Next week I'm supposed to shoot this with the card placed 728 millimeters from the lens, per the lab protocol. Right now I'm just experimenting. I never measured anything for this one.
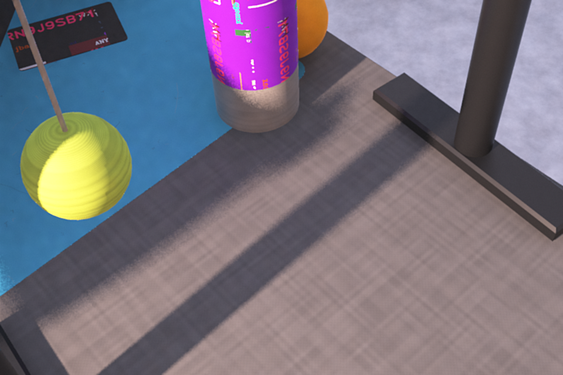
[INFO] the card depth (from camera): 592 millimeters
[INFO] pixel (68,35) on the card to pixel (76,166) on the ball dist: 366 millimeters
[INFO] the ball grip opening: 39 millimeters
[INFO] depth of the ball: 258 millimeters
